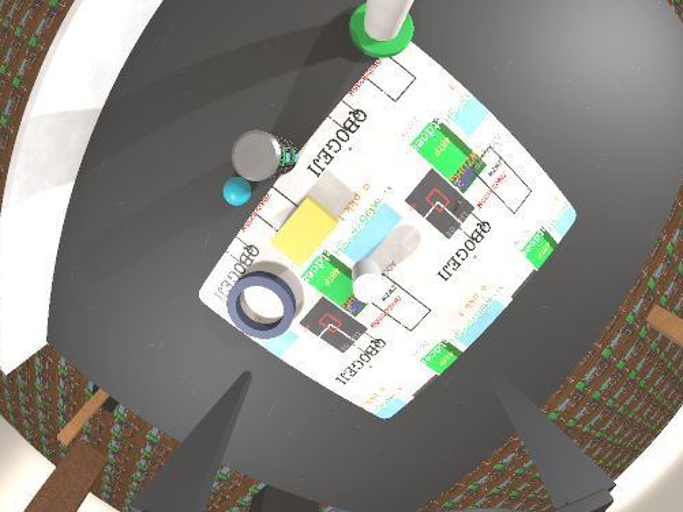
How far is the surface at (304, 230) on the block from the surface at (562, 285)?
46.2cm
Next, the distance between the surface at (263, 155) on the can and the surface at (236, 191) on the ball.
12.3cm
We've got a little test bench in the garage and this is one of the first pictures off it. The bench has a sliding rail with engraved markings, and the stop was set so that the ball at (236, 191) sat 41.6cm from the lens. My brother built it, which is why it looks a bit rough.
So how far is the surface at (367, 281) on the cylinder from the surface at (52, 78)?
52.6cm
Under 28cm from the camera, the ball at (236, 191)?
No
